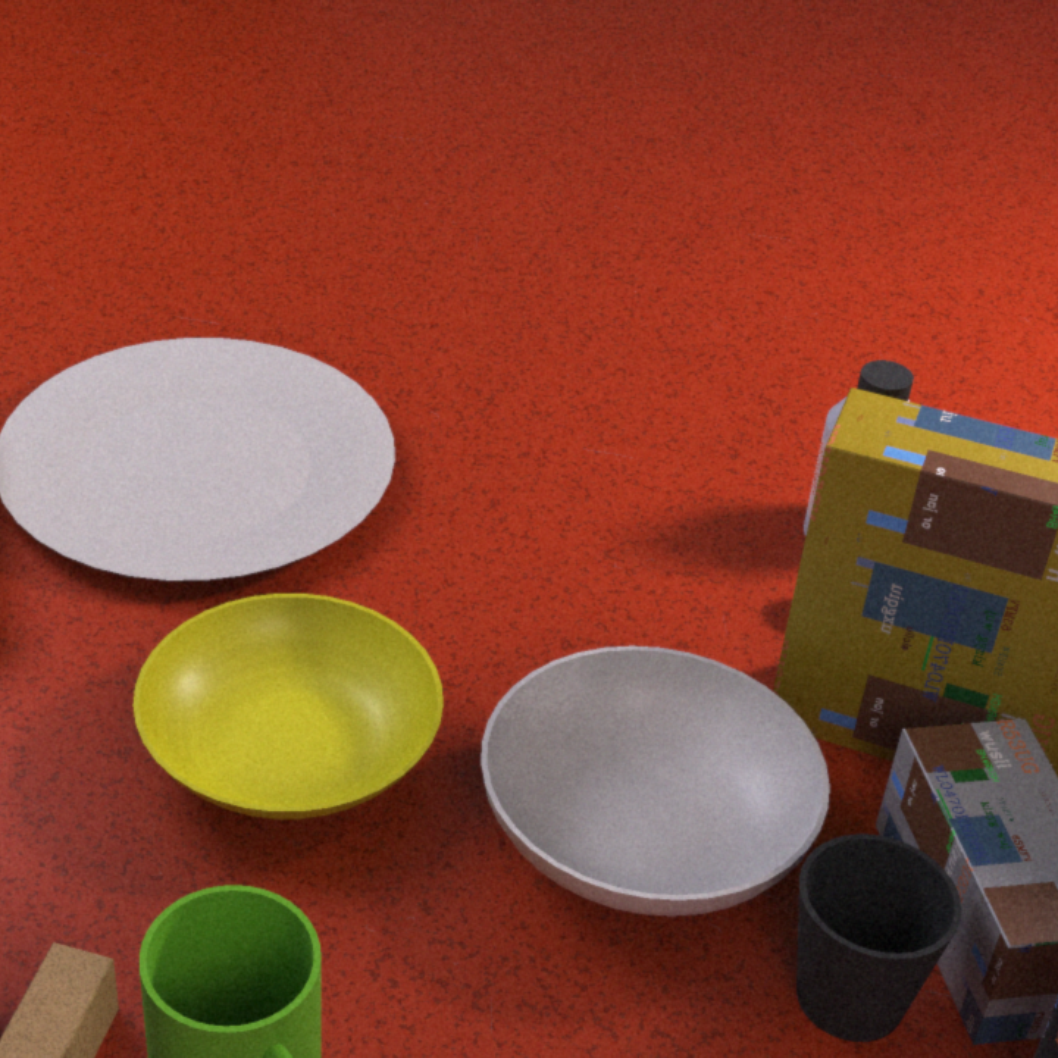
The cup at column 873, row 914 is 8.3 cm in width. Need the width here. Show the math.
Real size: about 8.3 cm (as stated)
So the width is 8.3 cm.
